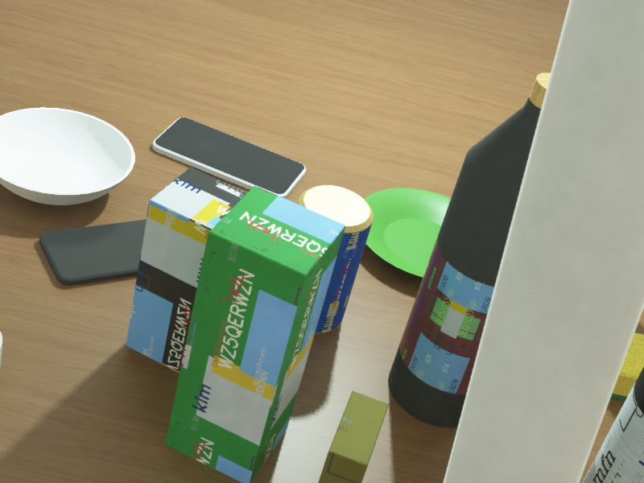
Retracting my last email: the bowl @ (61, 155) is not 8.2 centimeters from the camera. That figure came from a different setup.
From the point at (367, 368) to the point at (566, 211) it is 57.3 centimeters.
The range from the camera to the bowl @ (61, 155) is 115.1 centimeters.
